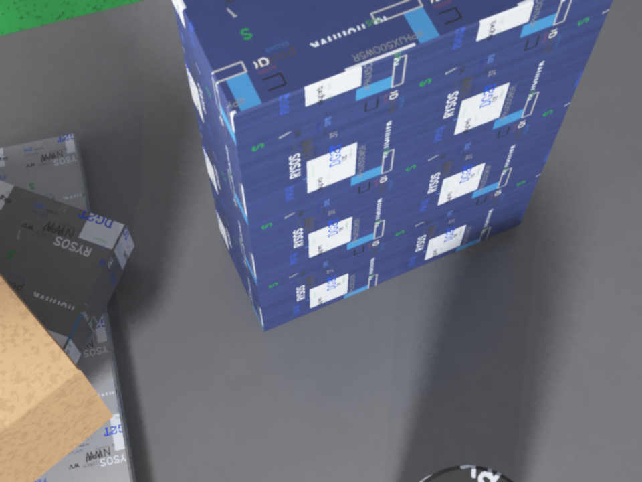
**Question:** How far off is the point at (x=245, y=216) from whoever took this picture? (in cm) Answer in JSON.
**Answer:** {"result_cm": 44.2}

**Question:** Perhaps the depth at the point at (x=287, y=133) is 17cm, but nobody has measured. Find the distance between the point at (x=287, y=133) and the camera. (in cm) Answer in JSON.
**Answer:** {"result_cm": 38.8}

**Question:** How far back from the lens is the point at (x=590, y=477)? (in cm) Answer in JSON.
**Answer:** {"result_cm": 53.8}

